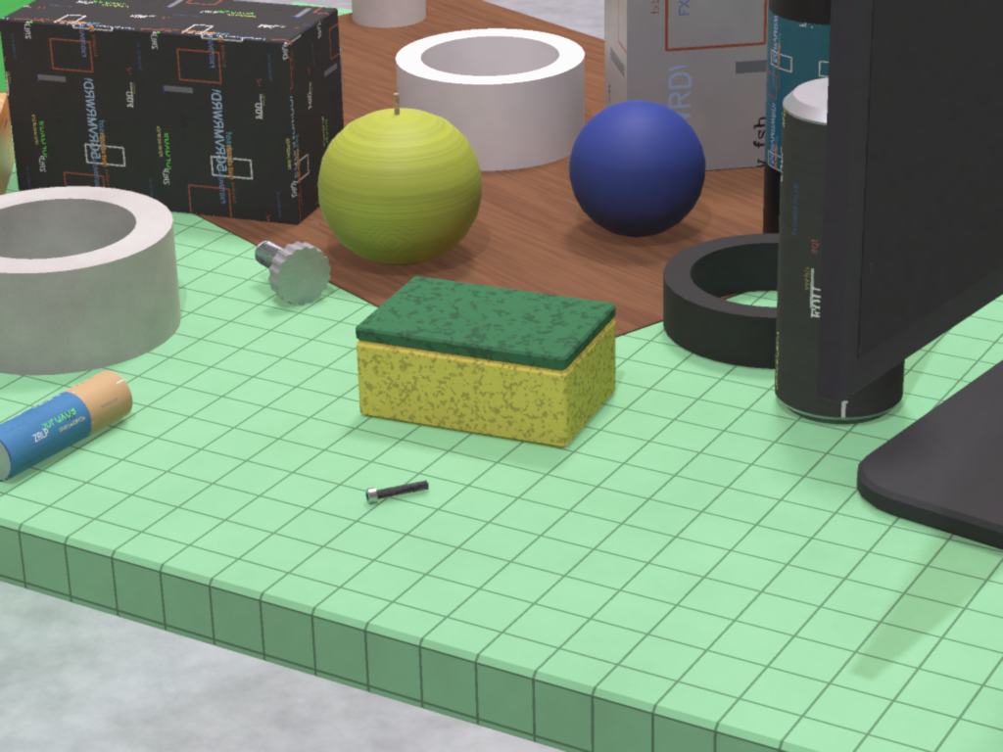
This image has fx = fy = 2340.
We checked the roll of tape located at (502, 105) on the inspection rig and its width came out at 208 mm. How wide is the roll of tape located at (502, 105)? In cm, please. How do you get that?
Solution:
True span ≈ 20.8 cm (from the question)
So the width is 20.8 cm.
